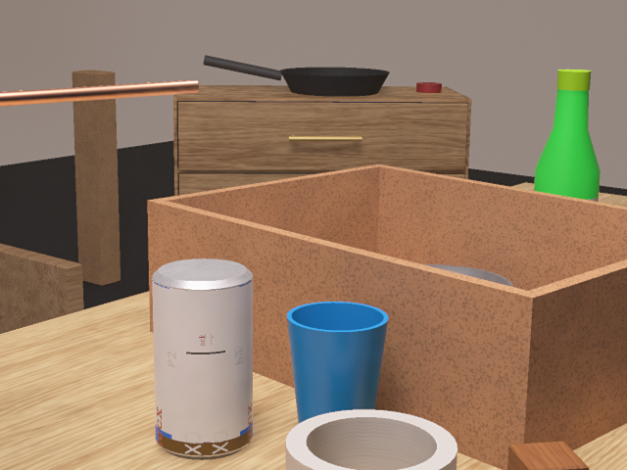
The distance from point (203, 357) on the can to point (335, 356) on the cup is 8.5 centimetres.
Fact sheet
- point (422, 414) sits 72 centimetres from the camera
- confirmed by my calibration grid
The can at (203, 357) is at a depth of 66.7 centimetres.
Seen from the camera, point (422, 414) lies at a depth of 72 centimetres.
